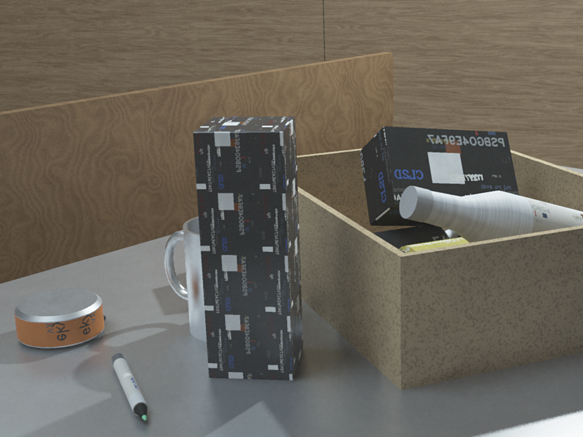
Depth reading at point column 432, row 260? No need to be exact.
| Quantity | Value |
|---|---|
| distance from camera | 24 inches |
24 inches
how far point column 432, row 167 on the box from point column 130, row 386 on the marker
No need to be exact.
about 12 inches
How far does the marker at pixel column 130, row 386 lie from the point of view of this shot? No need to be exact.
about 25 inches
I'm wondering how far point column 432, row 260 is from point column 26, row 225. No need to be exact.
about 22 inches
